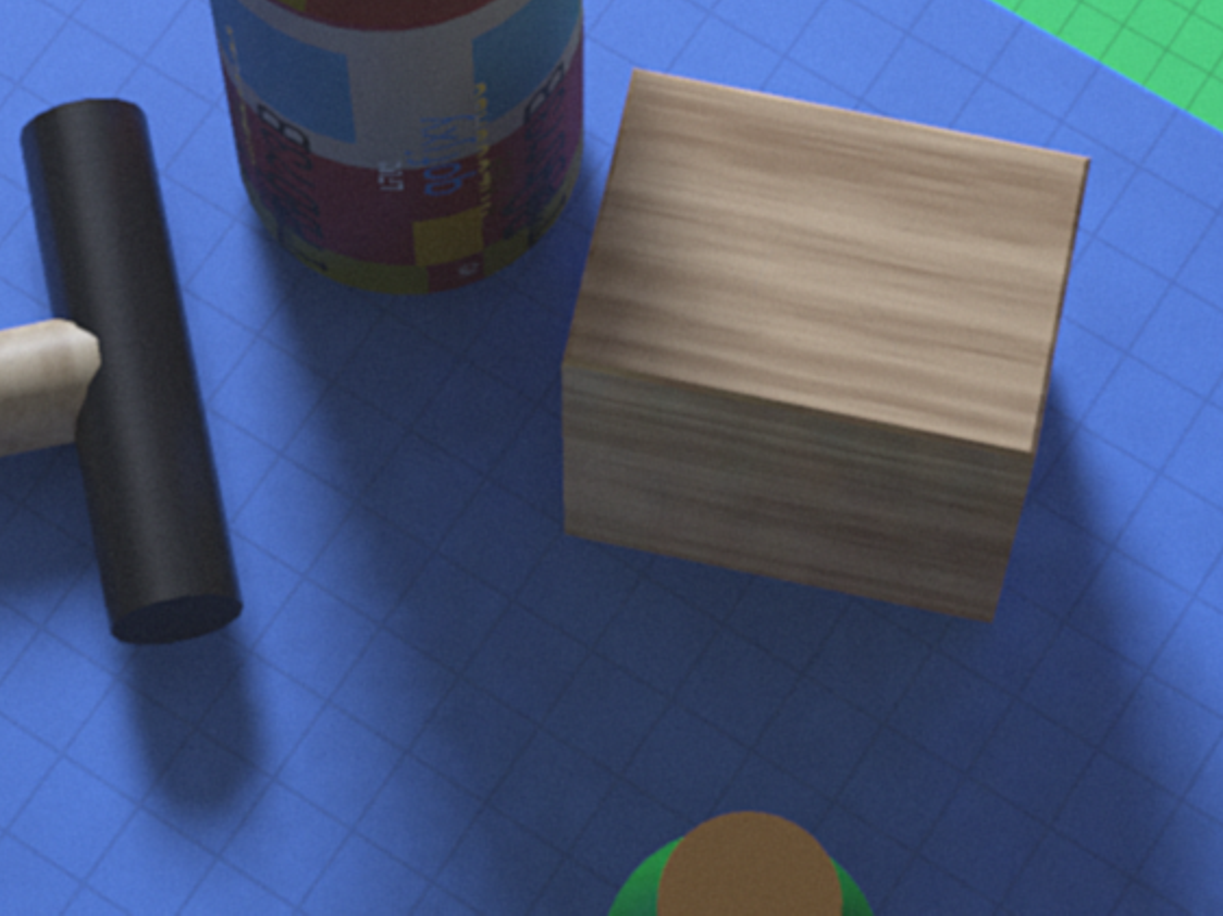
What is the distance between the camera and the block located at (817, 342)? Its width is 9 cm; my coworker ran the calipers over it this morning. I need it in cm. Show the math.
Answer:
Physical size ≈ 9.0 cm, as given
Edges: (579, 298), (1044, 391)
Size in the image = √((1044 - 579)² + (391 - 298)²) = 474 px
Focal length ≈ 4390 px
Distance from the camera = focal length · physical size / size in the image = 4390 · 9.0 / 474 = 83.4 cm
